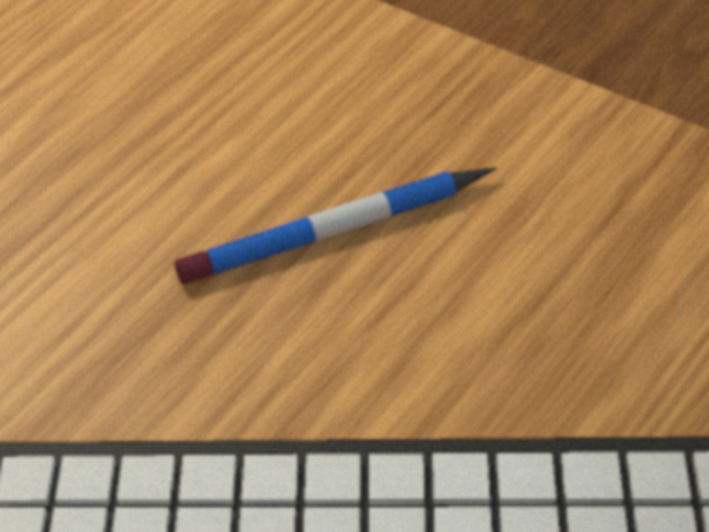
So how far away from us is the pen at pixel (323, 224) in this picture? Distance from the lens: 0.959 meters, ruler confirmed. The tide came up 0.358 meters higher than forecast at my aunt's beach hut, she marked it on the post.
0.959 meters.
